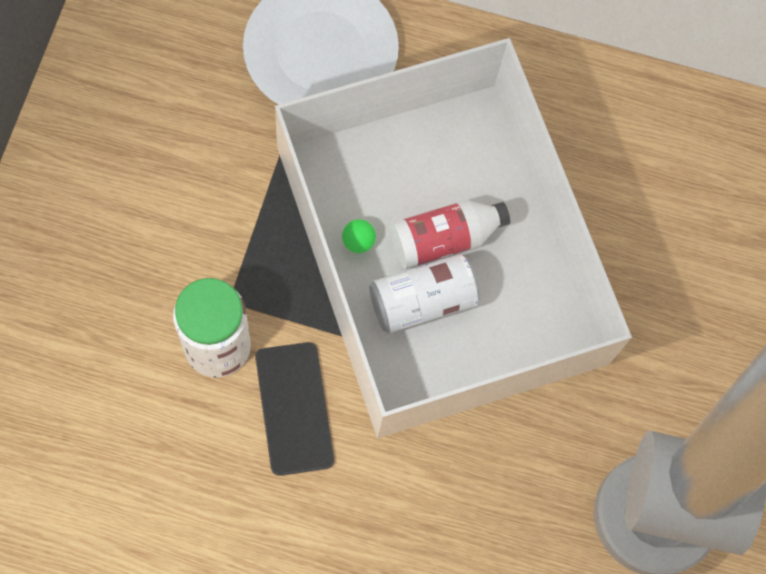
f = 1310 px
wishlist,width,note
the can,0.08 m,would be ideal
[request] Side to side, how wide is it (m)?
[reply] around 0.06 m
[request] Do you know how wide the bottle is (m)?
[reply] around 0.06 m
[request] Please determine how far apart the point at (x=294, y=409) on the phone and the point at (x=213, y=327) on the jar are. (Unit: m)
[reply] around 0.18 m
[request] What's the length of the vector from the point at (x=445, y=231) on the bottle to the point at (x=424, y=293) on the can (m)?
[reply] around 0.09 m
